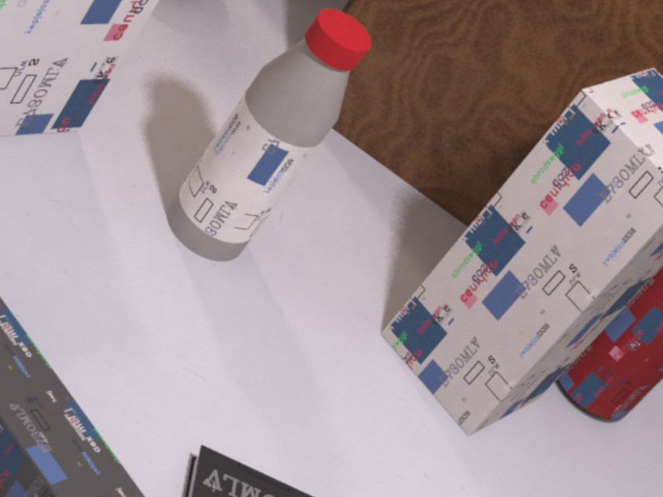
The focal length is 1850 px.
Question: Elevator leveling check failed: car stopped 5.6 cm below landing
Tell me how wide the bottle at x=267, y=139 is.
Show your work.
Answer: Depth ≈ 92.8 cm
Edge pixels: (234, 108), (308, 159)
Apparent size = √((308 − 234)² + (159 − 108)²) = 90 px
Physical size = depth × apparent size / focal length = 92.8 × 90 / 1850 = 4.5 cm
